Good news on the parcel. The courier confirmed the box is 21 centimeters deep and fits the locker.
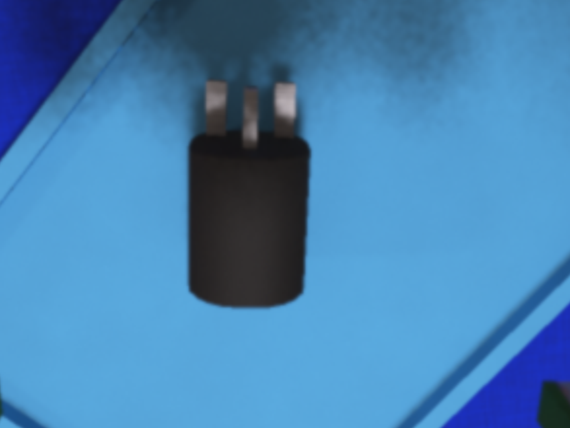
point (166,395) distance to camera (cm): 27
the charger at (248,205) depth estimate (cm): 20
